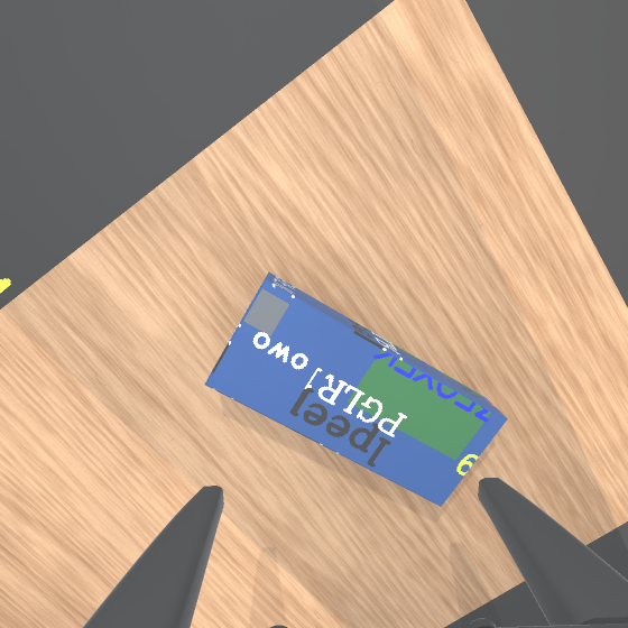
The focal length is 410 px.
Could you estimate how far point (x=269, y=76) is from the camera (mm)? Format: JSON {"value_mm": 148}
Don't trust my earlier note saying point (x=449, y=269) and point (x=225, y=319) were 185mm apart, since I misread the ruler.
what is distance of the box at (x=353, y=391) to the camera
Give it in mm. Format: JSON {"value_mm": 156}
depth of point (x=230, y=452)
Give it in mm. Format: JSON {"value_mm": 183}
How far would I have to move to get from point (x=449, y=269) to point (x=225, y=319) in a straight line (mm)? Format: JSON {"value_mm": 94}
